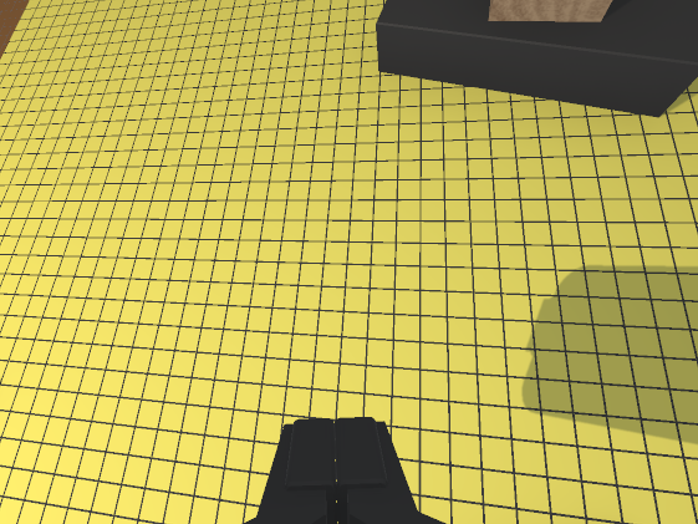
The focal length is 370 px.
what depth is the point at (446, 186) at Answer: 0.205 meters.
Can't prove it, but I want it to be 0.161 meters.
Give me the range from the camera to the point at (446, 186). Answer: 0.205 meters.
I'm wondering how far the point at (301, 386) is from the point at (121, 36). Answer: 0.3 meters.
